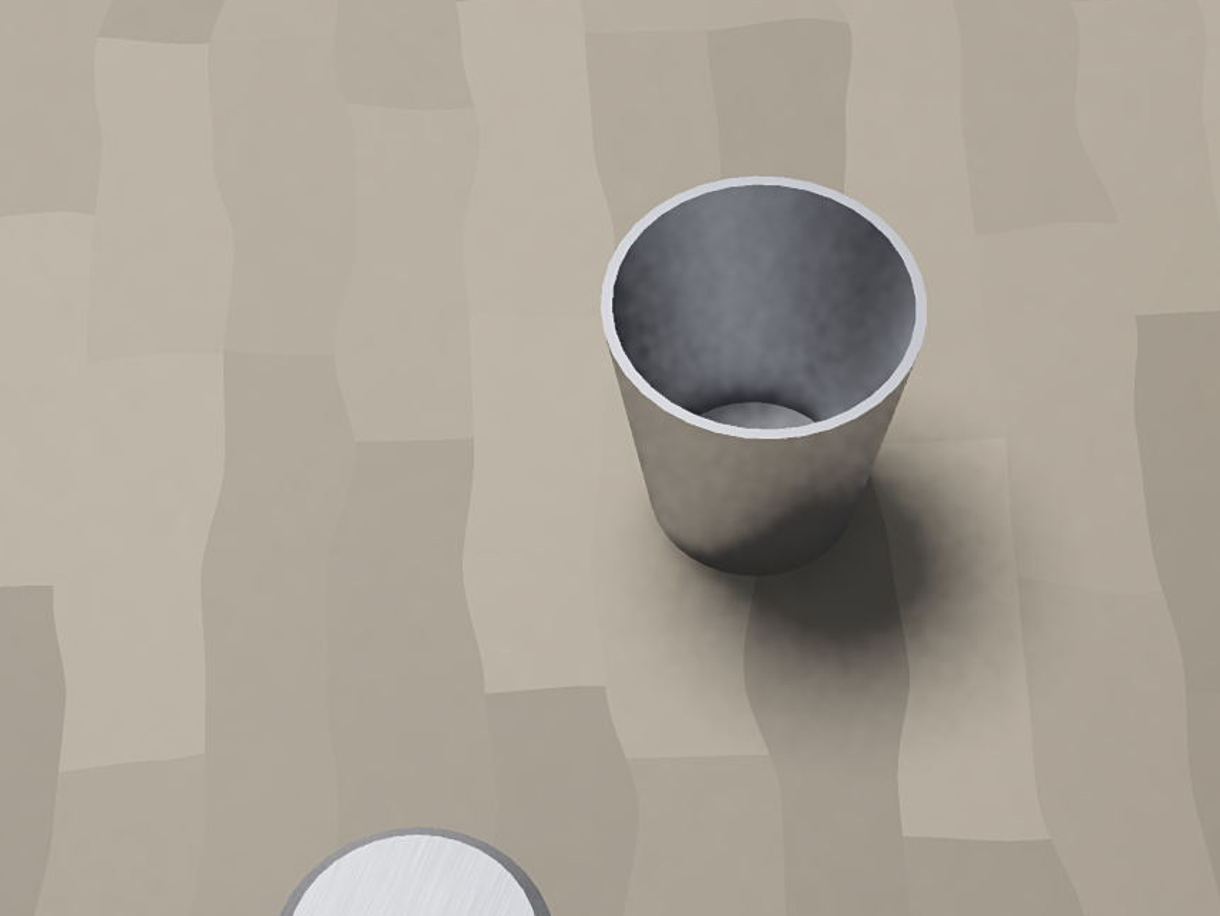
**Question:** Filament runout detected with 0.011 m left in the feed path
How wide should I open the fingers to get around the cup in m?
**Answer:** 0.085 m

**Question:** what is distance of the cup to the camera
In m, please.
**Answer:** 0.874 m

